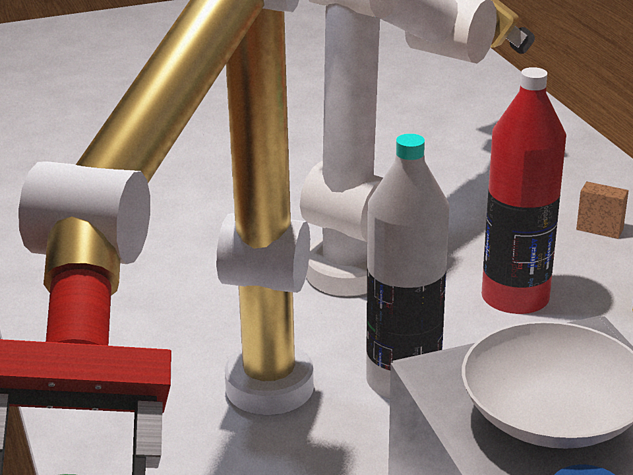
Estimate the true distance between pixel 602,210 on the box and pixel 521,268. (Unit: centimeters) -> 23.8
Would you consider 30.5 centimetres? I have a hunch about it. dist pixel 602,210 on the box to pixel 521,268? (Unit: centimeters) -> 23.8
